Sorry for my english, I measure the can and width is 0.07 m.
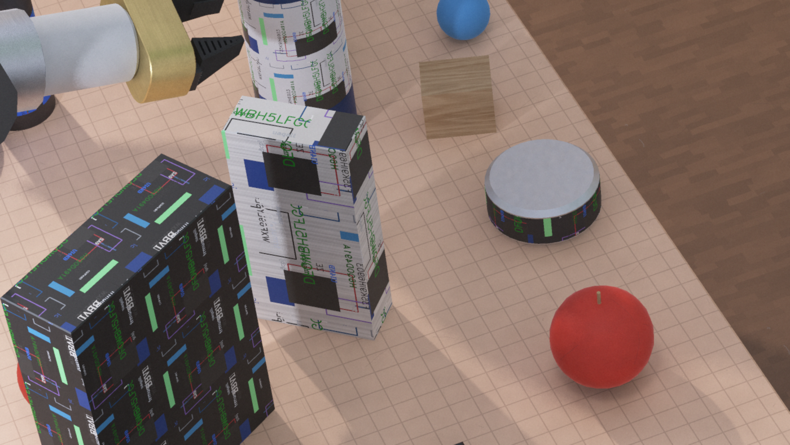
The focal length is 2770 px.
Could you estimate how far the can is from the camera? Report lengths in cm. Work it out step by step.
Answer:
True size = 7.0 cm (given)
Endpoints: (485, 195), (600, 188)
Size in pixels = √((600 - 485)² + (195 - 188)²) = 115 px
Depth = focal length × true size / size in pixels = 2770 × 7.0 / 115 = 168.6 cm
